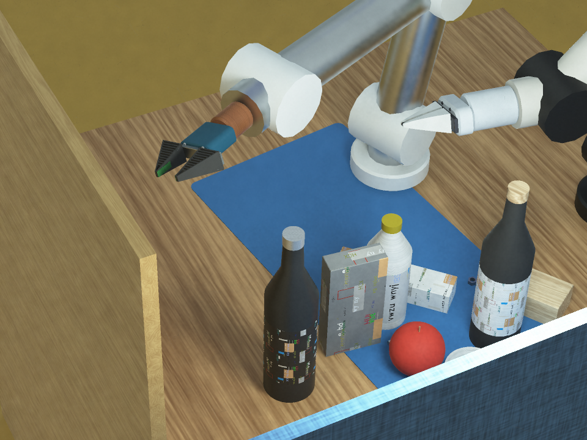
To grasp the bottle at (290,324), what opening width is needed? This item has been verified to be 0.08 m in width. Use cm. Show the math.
Actual span ≈ 8.0 cm (as stated)
There's nothing to calculate: the width is 8.0 cm.
